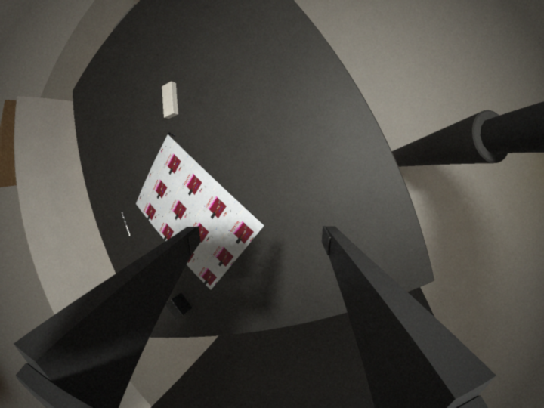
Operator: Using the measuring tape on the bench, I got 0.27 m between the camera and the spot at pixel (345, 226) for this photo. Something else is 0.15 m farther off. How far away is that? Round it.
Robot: 0.42 m
